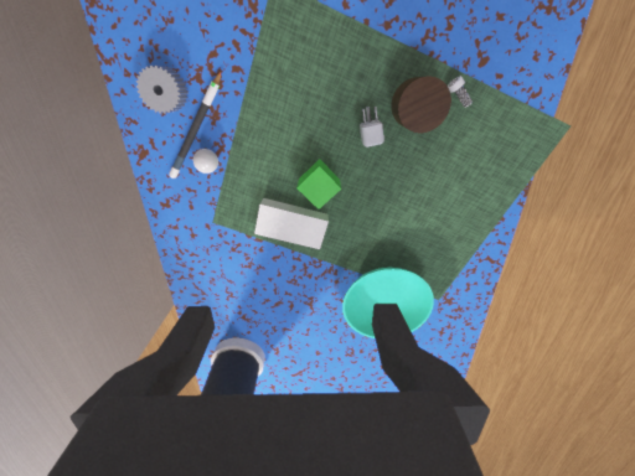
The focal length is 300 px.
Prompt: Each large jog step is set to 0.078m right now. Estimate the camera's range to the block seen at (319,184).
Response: Approximately 0.337m.

